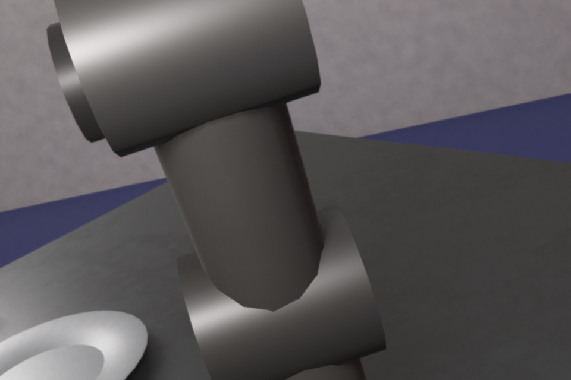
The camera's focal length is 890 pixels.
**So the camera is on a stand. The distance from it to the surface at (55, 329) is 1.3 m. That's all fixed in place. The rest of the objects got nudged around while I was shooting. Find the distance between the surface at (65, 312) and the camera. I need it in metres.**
1.388

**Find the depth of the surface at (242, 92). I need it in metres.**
0.551

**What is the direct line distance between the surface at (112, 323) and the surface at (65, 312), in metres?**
0.161

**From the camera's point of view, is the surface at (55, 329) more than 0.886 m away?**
yep

